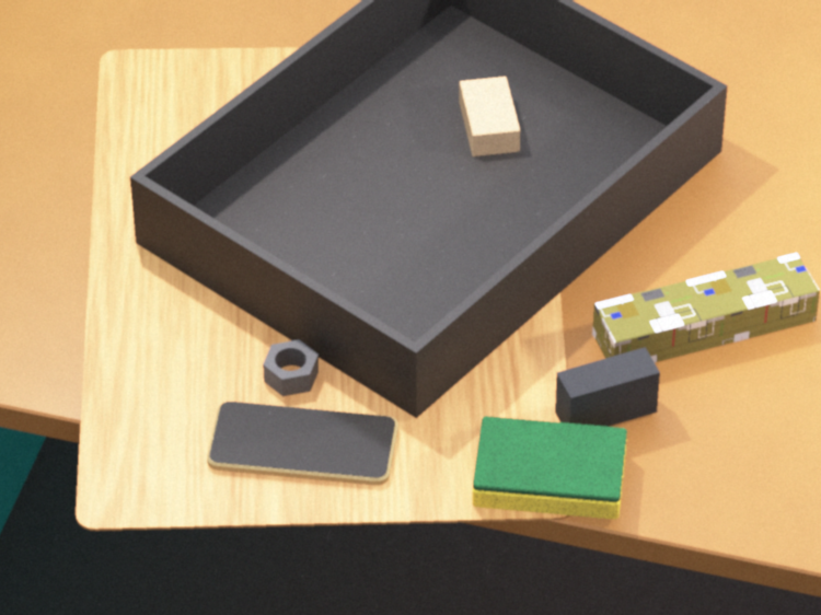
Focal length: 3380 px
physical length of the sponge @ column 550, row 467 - 0.11 m.
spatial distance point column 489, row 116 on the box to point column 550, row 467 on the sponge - 0.39 m.
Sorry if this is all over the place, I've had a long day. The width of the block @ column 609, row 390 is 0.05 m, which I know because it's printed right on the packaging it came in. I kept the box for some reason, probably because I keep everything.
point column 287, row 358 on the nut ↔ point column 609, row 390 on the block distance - 0.25 m.
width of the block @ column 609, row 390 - 0.05 m.
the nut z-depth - 2.54 m.
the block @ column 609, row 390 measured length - 0.08 m.
